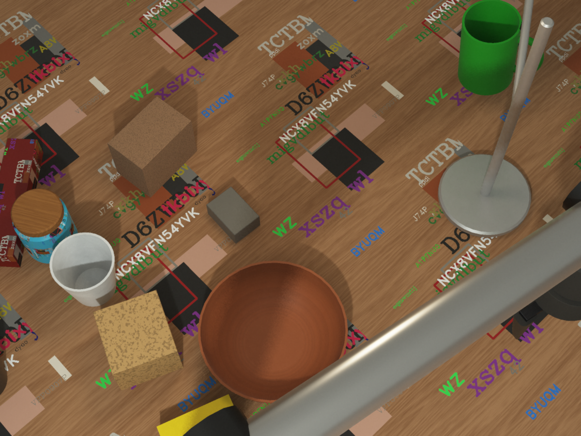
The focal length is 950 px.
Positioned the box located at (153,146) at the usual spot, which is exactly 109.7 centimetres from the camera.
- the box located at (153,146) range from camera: 109.7 centimetres
